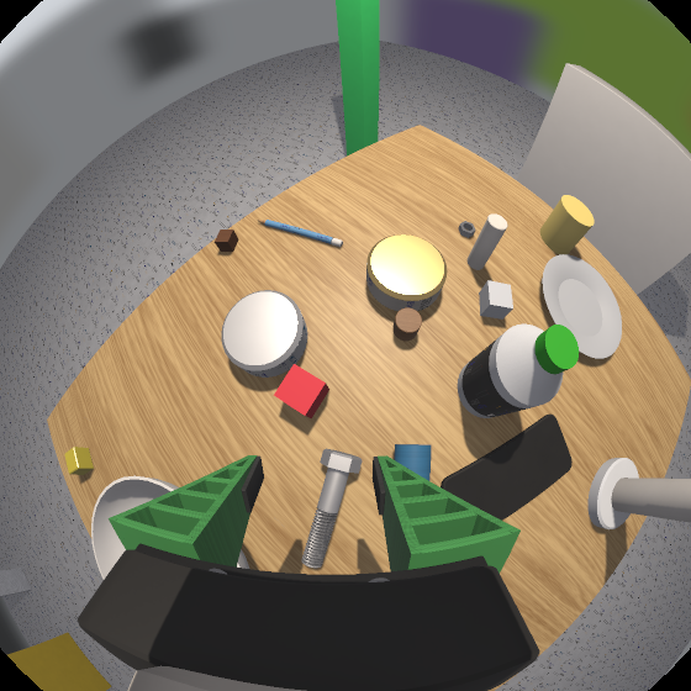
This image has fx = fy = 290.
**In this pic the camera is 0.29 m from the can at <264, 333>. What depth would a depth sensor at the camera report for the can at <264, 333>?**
0.29 m

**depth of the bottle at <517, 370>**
~0.188 m

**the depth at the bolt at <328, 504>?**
~0.242 m

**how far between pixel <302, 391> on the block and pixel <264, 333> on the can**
~0.074 m

